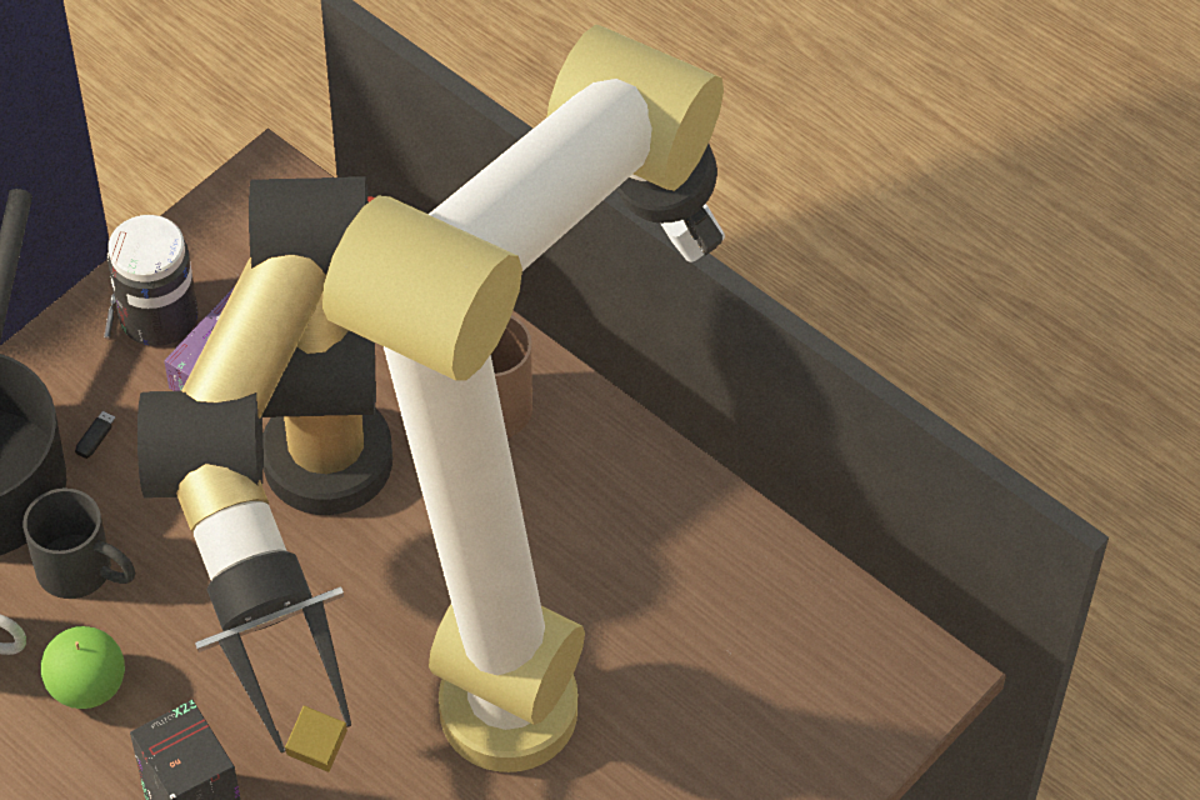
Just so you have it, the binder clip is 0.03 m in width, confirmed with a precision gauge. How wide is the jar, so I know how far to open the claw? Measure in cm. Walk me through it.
Depth ~ 292.8 cm
Edges: (113, 287), (191, 273)
Span in the image = sqrt((191 - 113)**2 + (287 - 273)**2) = 79 px
Focal length ~ 3150 px
Actual span = depth * span in the image / focal length = 292.8 * 79 / 3150 = 7.3 cm
